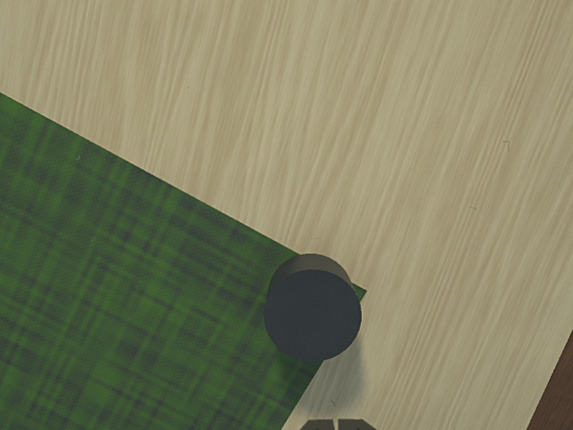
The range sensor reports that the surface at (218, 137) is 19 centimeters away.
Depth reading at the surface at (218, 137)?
19 centimeters
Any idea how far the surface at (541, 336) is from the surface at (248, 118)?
19.3 centimeters
